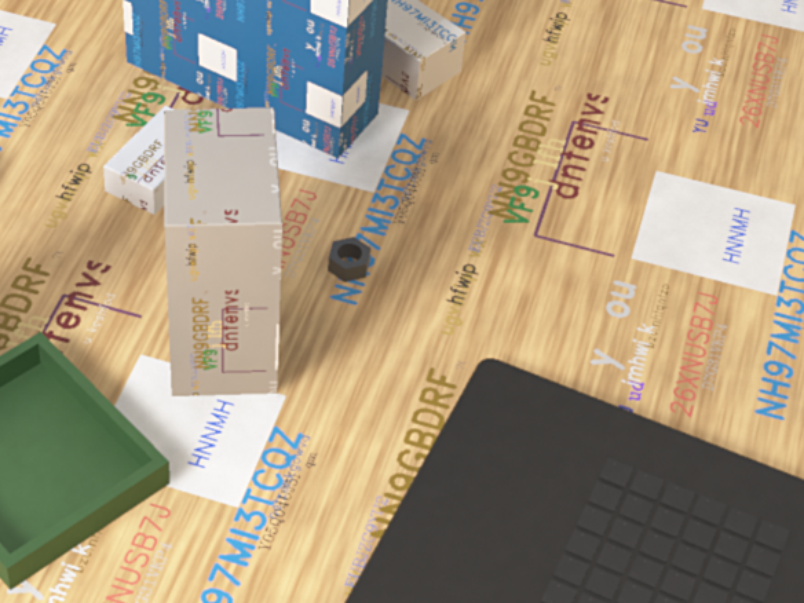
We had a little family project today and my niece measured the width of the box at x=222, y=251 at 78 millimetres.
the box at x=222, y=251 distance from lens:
1214 millimetres
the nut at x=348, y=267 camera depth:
1400 millimetres
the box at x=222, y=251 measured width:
78 millimetres
